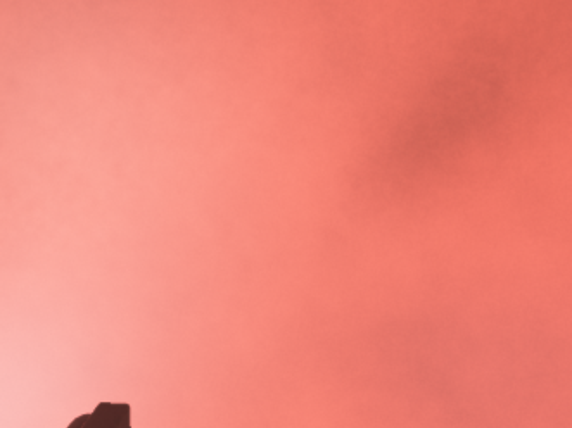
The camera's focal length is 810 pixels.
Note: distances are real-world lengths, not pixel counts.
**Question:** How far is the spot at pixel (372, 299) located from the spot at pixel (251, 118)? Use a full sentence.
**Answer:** As the crow flies, the spot at pixel (372, 299) to the spot at pixel (251, 118) is 5.6cm.

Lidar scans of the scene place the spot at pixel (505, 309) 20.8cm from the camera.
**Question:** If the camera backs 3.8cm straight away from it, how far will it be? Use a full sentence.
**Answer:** It works out to 24.6cm.

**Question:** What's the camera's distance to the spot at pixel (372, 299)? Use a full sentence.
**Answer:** The distance from the camera to the spot at pixel (372, 299) is 21.1cm.

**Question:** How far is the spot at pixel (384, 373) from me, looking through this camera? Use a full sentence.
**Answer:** The depth of the spot at pixel (384, 373) is 21.5cm.

